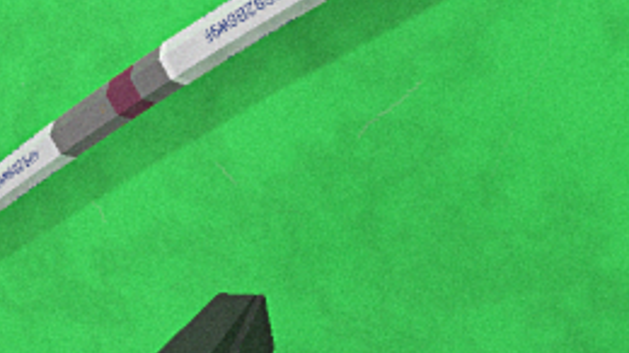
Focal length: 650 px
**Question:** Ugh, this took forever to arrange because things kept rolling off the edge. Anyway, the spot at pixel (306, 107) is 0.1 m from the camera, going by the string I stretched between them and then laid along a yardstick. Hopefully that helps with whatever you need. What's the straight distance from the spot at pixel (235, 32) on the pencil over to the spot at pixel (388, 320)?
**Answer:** about 0.055 m

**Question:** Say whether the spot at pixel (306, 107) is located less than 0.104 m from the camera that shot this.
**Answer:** yes

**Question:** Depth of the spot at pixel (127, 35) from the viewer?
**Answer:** about 0.102 m

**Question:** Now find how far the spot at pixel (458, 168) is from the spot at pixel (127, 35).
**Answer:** about 0.057 m

